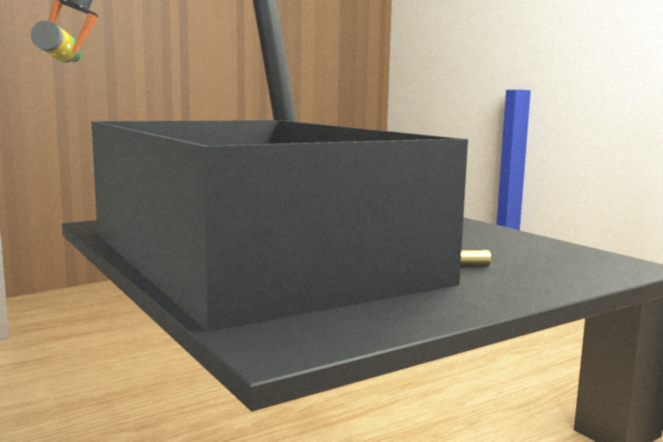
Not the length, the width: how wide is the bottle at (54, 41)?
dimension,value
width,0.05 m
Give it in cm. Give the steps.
Actual size = 5.0 cm (from the question)
There's nothing to calculate: the width is 5.0 cm.
